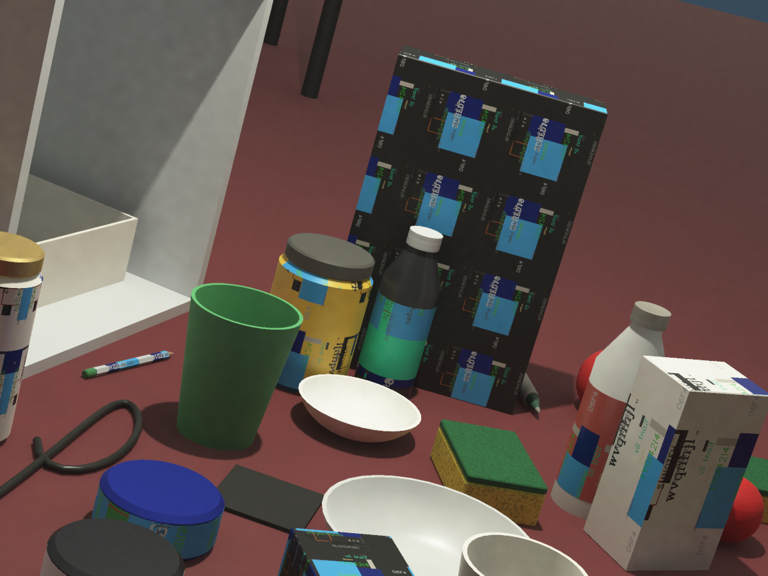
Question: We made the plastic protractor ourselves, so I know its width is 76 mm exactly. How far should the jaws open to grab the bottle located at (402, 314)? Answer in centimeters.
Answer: 5.2 centimeters

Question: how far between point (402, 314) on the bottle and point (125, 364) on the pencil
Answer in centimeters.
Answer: 24.3 centimeters

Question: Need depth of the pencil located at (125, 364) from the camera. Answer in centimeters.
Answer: 132.2 centimeters

